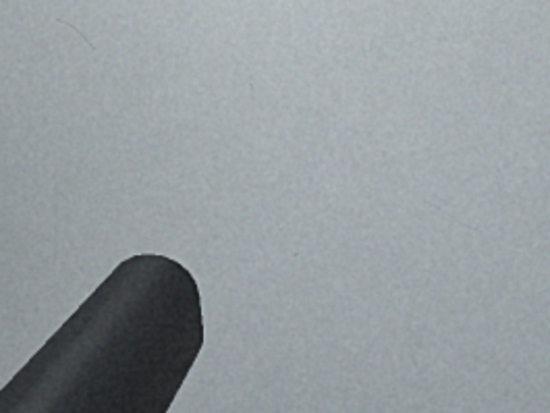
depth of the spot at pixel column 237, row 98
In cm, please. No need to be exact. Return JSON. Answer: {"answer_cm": 22}
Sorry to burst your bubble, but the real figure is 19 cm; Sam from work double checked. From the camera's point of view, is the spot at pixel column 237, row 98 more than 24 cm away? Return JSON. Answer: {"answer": false}
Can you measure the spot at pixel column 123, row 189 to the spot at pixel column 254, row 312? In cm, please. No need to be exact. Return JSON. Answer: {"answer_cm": 5}
